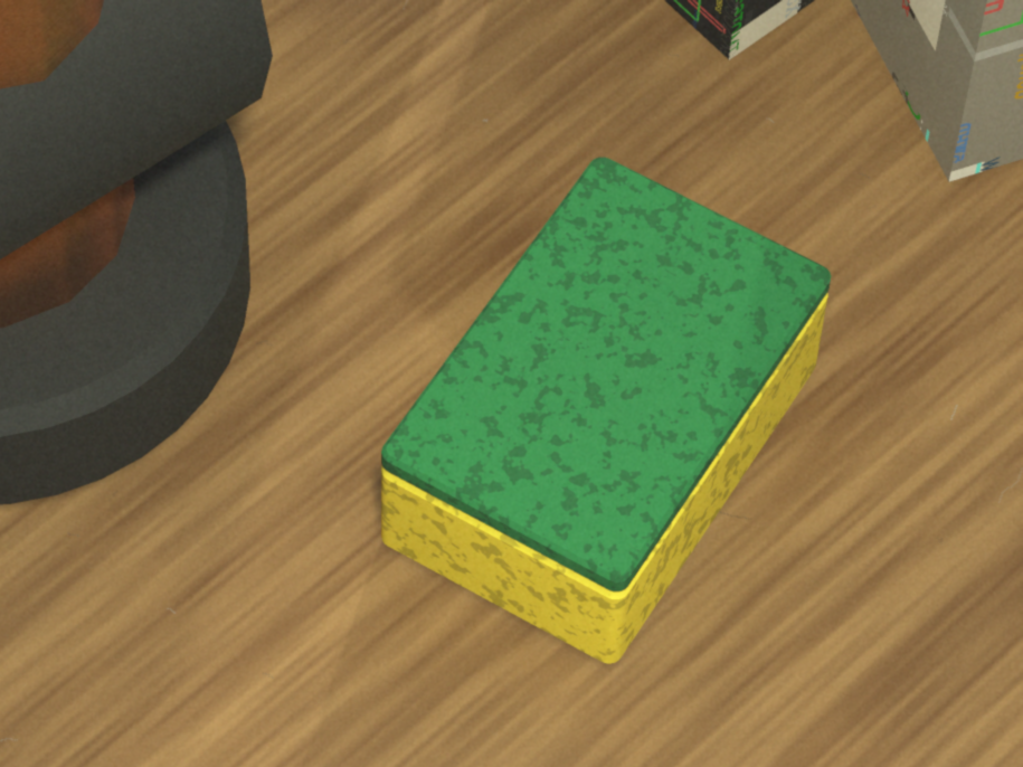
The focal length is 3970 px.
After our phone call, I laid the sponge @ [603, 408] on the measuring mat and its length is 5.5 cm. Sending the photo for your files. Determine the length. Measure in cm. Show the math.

Actual span ≈ 5.5 cm (given)
There's nothing to calculate: the length is 5.5 cm.
